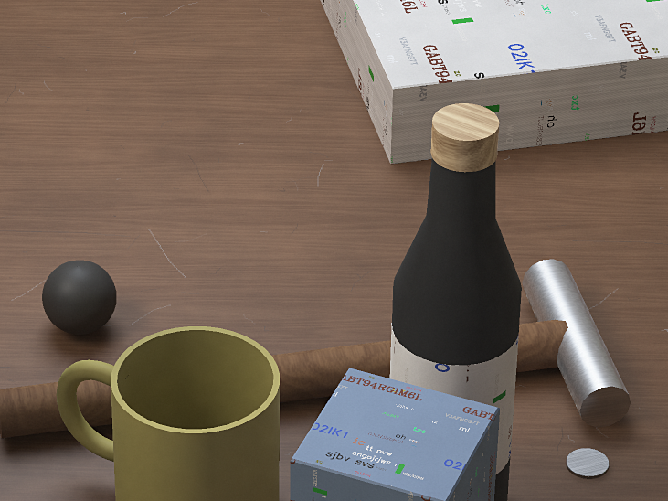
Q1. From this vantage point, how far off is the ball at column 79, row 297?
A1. Around 1.49 m

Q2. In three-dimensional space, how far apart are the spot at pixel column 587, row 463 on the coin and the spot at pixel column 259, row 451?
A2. Around 0.18 m

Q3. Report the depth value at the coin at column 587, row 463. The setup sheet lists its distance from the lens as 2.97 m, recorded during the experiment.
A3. 2.97 m

